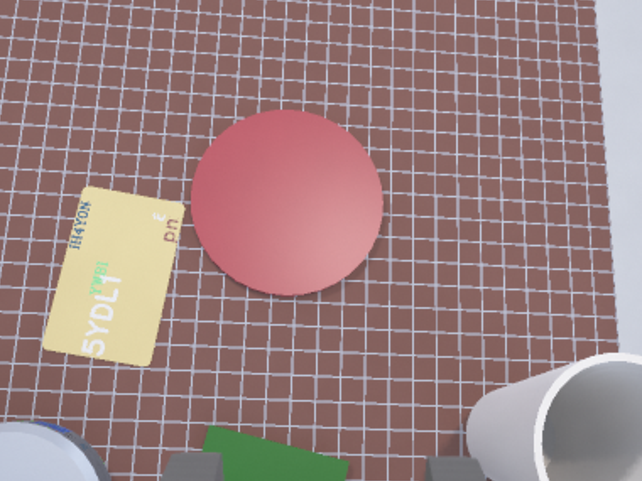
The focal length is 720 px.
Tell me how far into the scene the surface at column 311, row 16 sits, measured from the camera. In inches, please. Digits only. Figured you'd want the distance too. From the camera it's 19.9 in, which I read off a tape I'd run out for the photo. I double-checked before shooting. 19.9
